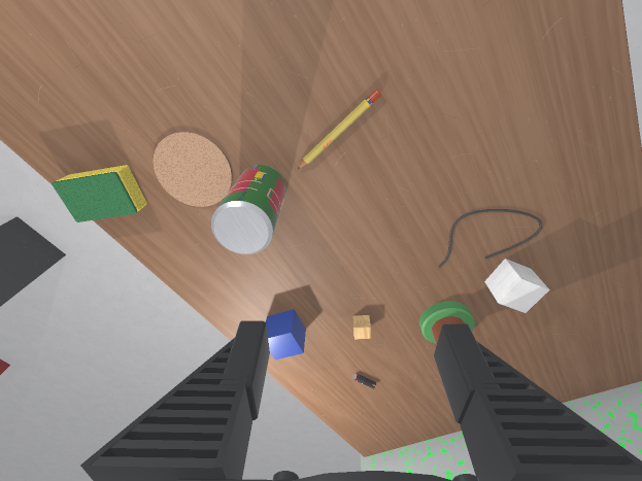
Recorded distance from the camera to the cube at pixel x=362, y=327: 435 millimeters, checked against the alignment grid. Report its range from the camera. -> 435 millimeters
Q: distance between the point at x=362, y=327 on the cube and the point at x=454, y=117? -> 281 millimeters
